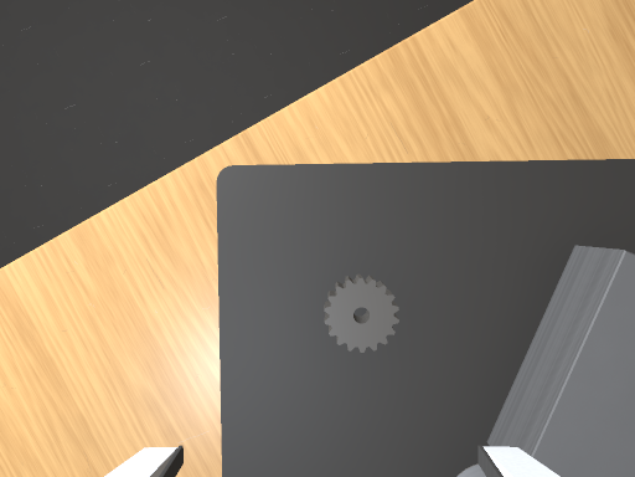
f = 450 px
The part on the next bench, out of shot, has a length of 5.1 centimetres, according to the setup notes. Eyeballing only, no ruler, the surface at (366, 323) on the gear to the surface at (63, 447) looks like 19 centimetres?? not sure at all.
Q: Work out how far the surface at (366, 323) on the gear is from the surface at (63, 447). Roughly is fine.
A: 24 centimetres
